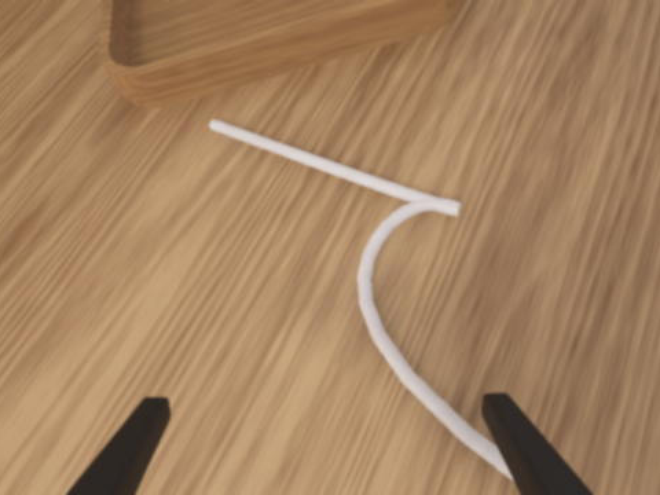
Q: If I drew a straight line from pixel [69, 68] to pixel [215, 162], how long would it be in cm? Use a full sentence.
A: Taking depth into account, pixel [69, 68] and pixel [215, 162] are 15.5 centimetres apart.
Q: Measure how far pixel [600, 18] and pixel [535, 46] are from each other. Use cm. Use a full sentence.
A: The 3D distance between pixel [600, 18] and pixel [535, 46] comes to 3.8 centimetres.
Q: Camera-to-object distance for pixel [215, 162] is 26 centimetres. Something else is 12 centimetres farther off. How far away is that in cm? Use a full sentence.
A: That would be 38 centimetres.
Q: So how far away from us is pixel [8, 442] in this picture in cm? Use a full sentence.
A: Seen from the camera, pixel [8, 442] lies at a depth of 20.6 centimetres.
